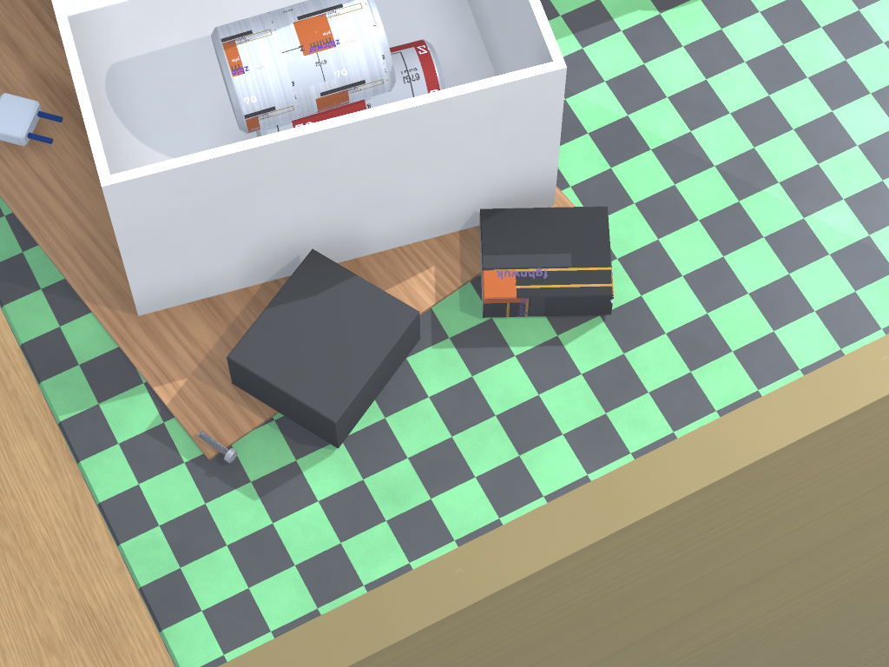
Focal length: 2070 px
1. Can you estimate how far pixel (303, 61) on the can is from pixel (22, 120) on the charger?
0.24 metres
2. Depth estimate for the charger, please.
1.47 metres
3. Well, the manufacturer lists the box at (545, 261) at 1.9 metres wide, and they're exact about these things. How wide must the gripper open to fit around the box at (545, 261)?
Roughly 0.09 metres. The 1.9 metres figure must have the wrong number or unit.
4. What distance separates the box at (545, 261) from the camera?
1.4 metres
